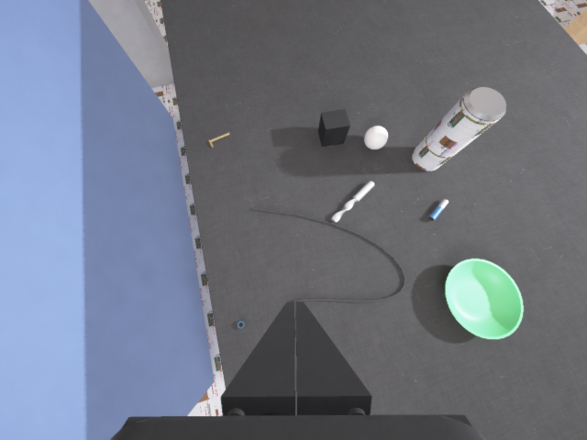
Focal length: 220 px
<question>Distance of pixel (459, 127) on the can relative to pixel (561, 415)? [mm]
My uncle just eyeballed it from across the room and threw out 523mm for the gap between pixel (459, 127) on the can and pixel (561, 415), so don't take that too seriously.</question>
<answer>412mm</answer>
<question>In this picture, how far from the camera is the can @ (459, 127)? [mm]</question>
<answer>294mm</answer>
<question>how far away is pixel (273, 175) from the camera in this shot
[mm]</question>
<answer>390mm</answer>
